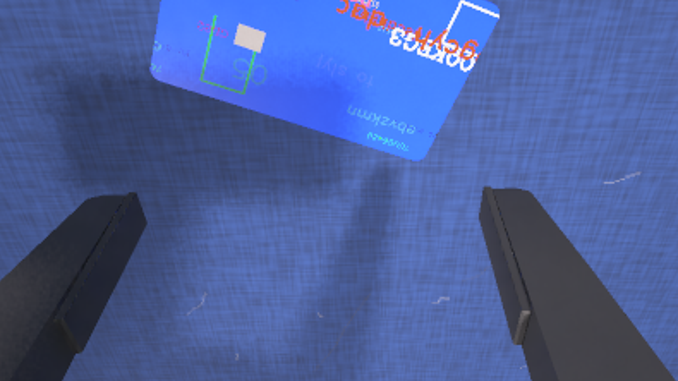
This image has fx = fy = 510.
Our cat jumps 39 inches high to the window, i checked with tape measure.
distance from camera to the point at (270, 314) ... 8.3 inches
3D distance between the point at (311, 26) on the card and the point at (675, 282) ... 6.8 inches
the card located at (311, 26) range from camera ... 5.4 inches
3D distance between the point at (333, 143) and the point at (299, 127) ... 0.5 inches
